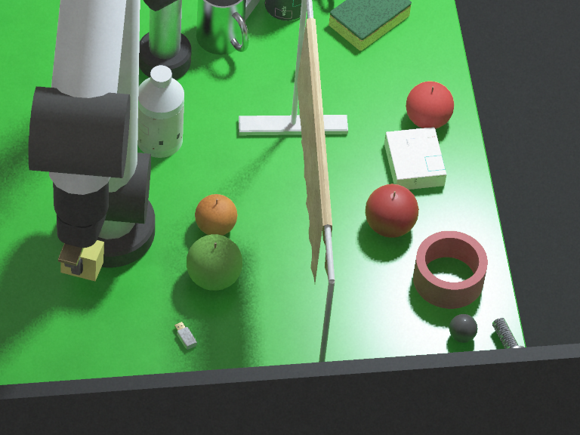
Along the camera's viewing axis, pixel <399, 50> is 3.9 m out.
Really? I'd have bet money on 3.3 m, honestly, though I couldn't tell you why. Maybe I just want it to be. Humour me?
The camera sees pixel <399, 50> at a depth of 3.9 m.
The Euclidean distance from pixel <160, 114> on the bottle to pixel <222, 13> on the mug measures 0.2 m.
